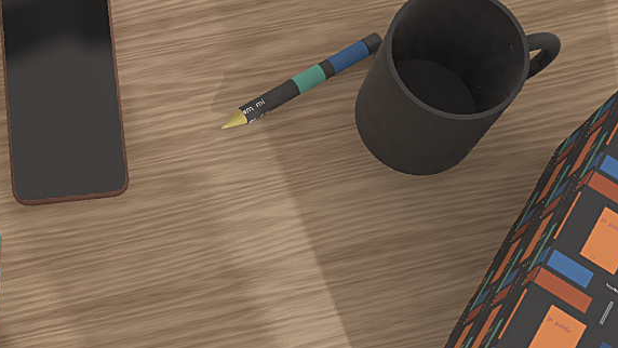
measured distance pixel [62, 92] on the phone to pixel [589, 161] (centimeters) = 32.9
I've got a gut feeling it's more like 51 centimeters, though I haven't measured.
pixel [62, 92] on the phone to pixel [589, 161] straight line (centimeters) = 32.9
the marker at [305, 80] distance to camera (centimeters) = 77.2
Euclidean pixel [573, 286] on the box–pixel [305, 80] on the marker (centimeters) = 24.7
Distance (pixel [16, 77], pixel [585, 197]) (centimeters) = 36.2
